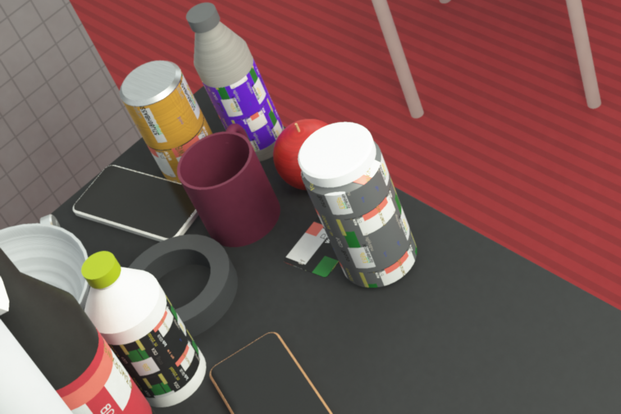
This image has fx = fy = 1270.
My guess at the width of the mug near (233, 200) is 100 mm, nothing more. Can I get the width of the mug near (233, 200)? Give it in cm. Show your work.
Depth: about 122.6 cm
Opposite edges: (194, 206), (264, 172)
Size in pixels = sqrt((264 - 194)^2 + (206 - 172)^2) = 78 px
Actual size = depth * size in pixels / focal length = 122.6 * 78 / 1270 = 7.5 cm
